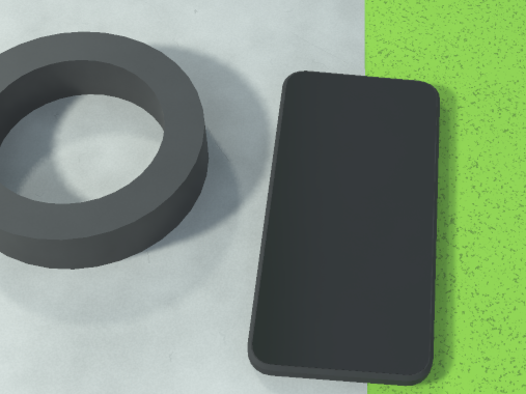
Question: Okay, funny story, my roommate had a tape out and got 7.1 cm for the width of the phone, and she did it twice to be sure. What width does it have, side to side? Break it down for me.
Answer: Real span = 7.1 cm (as stated)
Answer: 7.1 cm
